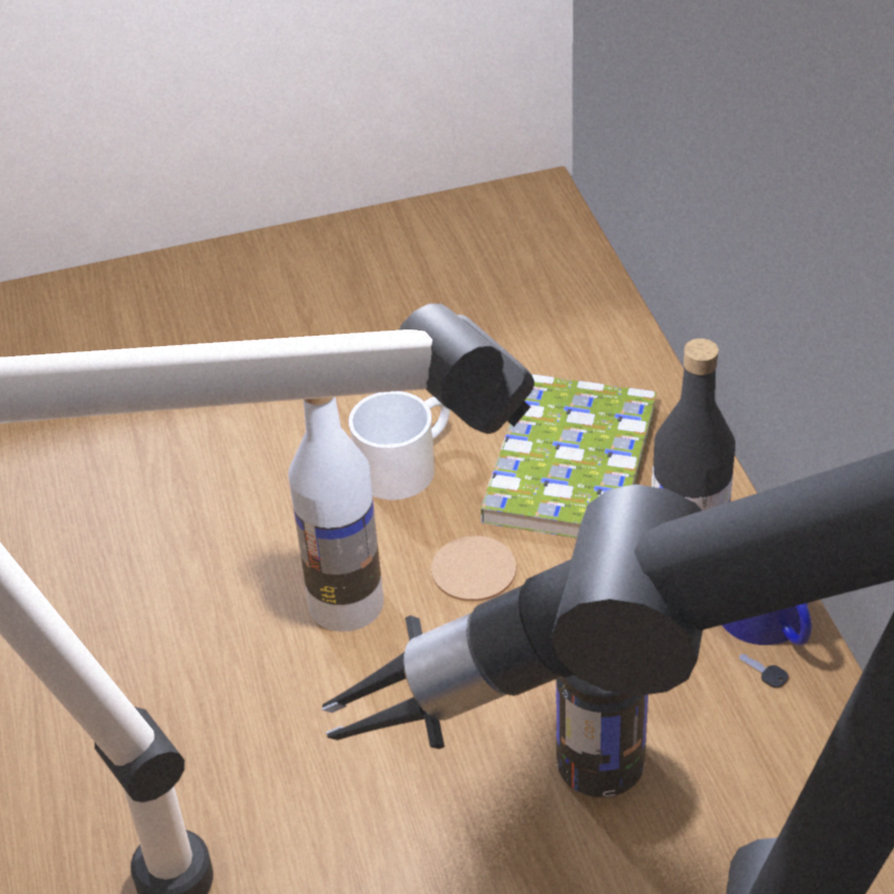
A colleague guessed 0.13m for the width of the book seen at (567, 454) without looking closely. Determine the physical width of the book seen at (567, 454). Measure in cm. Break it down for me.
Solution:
Distance from the camera ≈ 187.6 cm
Edge pixels: (505, 440), (637, 475)
Size in pixels = √((637 - 505)² + (475 - 440)²) = 137 px
Focal length ≈ 1760 px
Real size = distance from the camera · size in pixels / focal length = 187.6 · 137 / 1760 = 14.6 cm
